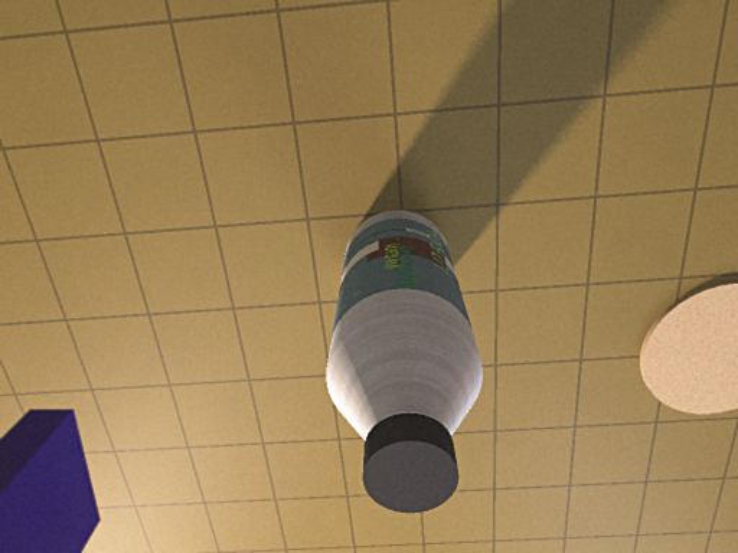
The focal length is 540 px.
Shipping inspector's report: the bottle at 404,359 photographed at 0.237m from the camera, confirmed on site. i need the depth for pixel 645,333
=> That's 0.43m.
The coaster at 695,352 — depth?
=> 0.43m from the camera.
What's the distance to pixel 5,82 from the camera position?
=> That's 0.361m.
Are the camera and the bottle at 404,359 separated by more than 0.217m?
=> yes
